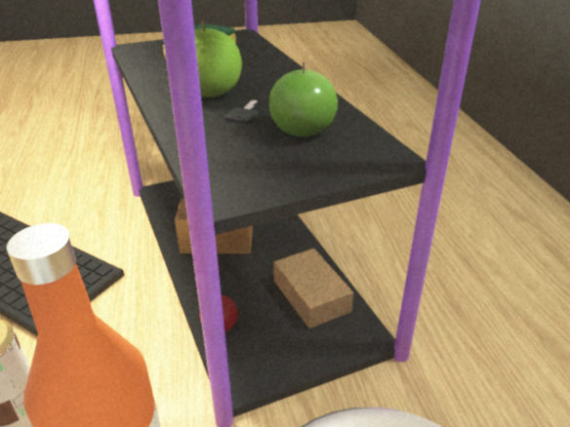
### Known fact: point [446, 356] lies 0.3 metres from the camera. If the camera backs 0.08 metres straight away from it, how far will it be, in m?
0.38 metres

